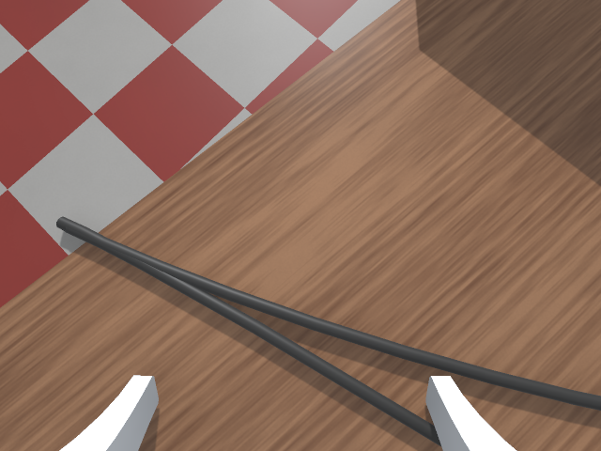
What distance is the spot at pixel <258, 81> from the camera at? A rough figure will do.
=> Roughly 15cm from the viewpoint.
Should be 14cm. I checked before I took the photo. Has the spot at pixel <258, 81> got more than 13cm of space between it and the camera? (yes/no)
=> Yes.
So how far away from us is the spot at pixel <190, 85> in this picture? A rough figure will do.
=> That's 14cm.
